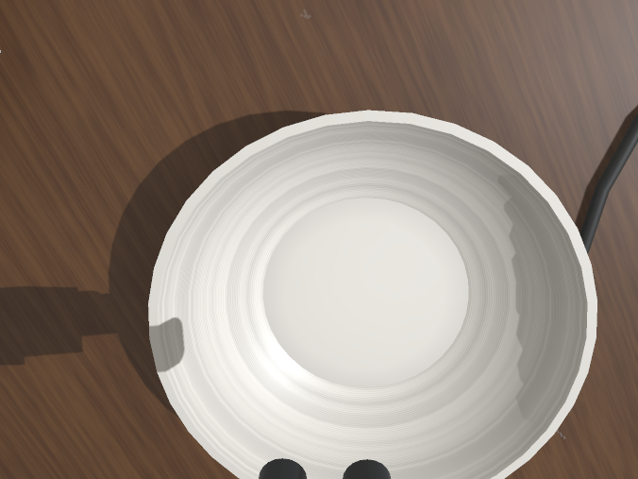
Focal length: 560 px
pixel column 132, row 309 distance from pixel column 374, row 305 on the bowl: 3.7 in
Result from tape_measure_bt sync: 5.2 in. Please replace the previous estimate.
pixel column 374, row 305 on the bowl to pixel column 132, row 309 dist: 5.2 in
